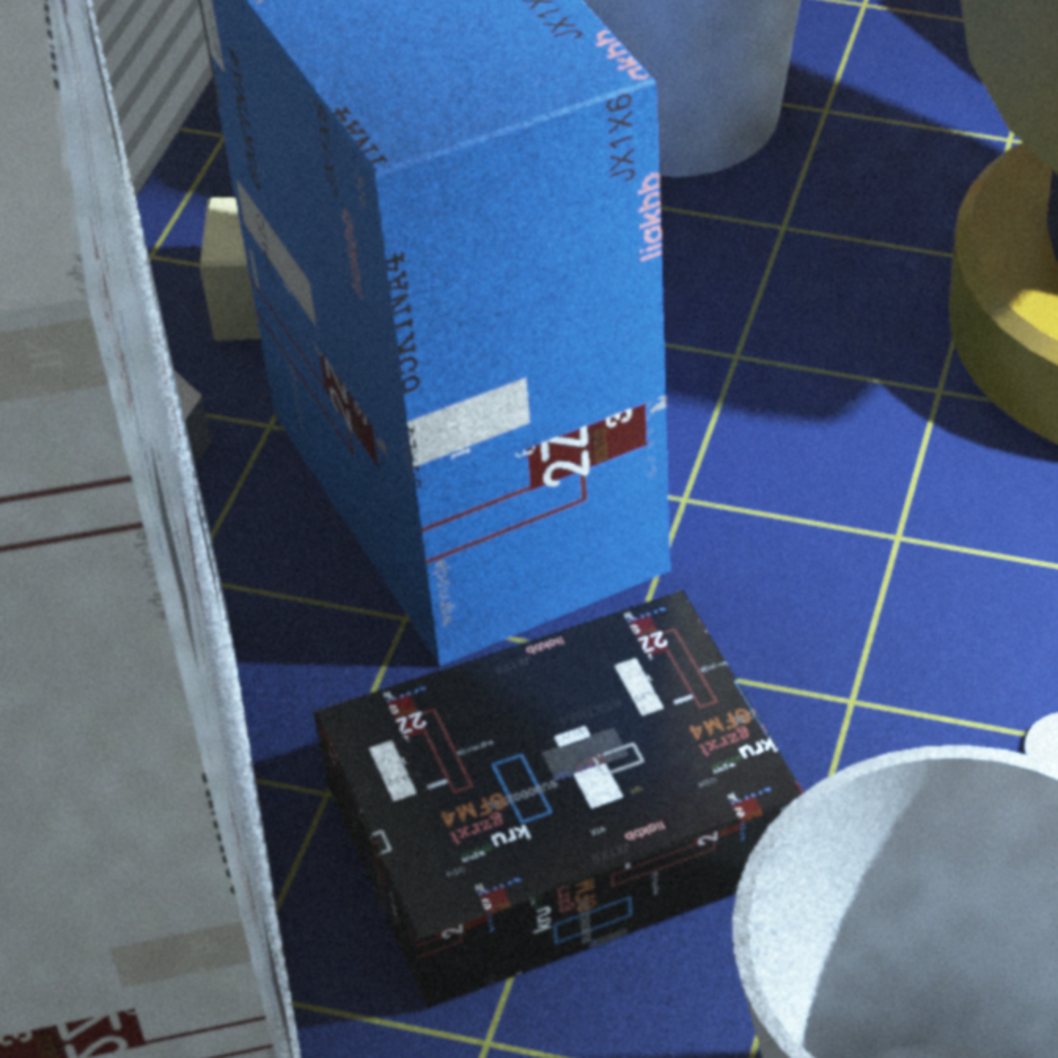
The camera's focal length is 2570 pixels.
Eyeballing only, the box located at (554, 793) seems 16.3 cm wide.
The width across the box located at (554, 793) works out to 9.5 cm.
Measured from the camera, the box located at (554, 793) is 57.5 cm away.
